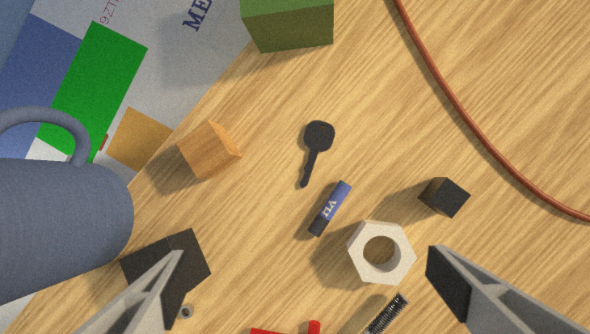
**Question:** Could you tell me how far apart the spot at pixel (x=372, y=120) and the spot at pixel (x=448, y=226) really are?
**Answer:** The vector from the spot at pixel (x=372, y=120) to the spot at pixel (x=448, y=226) has a length of 9.2 cm.

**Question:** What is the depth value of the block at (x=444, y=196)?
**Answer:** Seen from the camera, the block at (x=444, y=196) lies at a depth of 20.2 cm.

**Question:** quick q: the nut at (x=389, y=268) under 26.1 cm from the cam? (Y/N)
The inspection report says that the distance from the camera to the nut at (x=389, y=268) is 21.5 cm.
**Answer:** Y

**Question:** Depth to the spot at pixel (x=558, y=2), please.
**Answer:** Relative to the camera, the spot at pixel (x=558, y=2) sits at a depth of 22.2 cm.

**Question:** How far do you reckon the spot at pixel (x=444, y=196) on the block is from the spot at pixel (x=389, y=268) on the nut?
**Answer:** Straight-line distance, the spot at pixel (x=444, y=196) on the block to the spot at pixel (x=389, y=268) on the nut: 5.9 cm.

